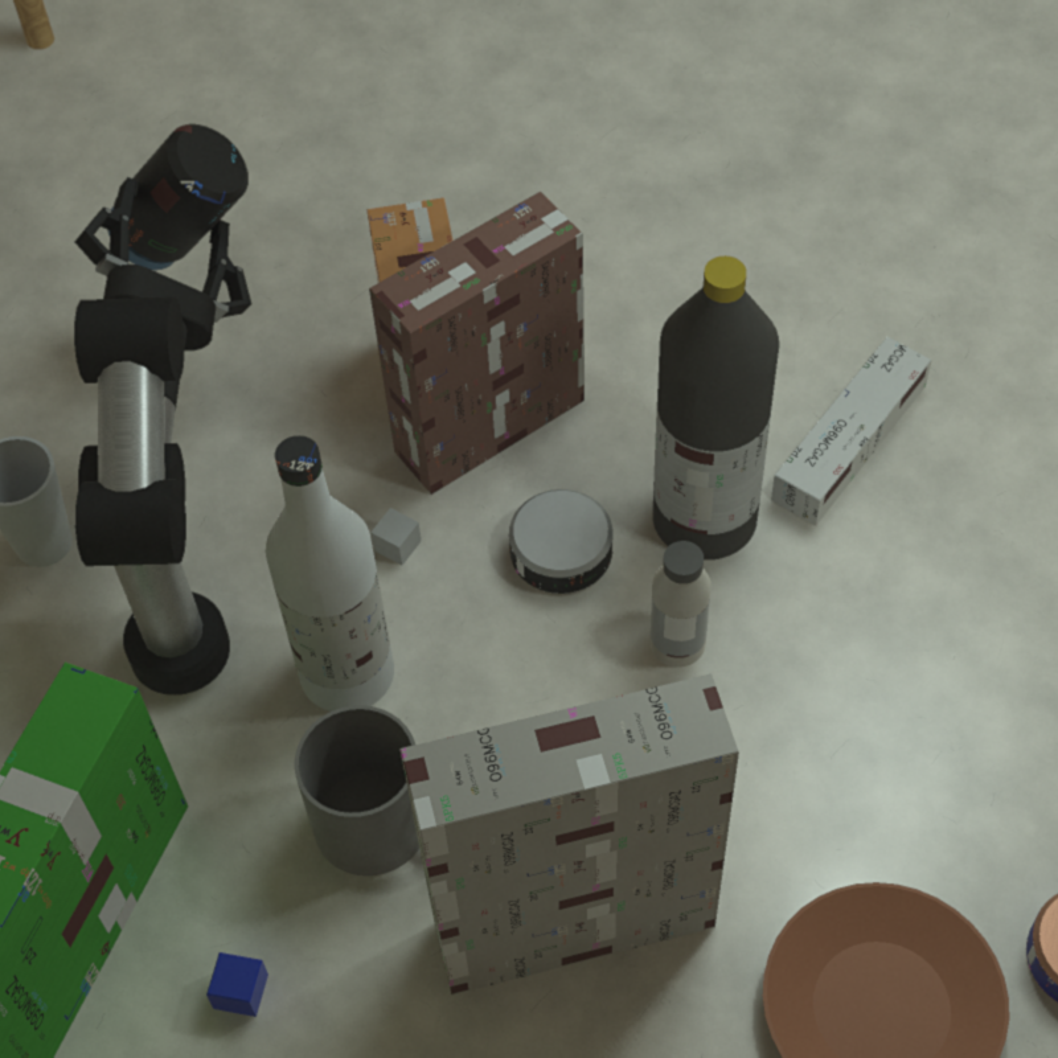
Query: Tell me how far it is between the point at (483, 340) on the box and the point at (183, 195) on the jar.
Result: approx. 0.9 feet
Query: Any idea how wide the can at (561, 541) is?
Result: approx. 0.3 feet
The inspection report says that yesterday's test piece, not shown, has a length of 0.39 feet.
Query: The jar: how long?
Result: approx. 0.4 feet
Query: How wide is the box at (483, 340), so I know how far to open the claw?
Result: approx. 0.6 feet
